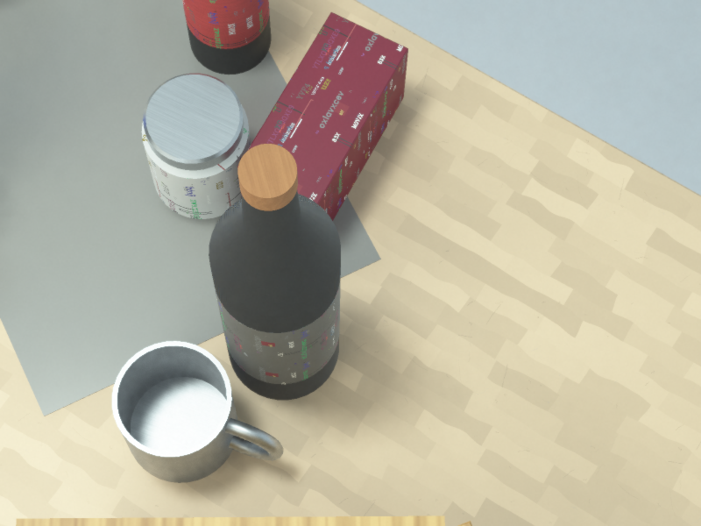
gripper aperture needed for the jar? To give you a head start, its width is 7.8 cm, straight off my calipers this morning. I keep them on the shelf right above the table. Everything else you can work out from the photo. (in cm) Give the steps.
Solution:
Actual size = 7.8 cm (as stated)
So the width is 7.8 cm.
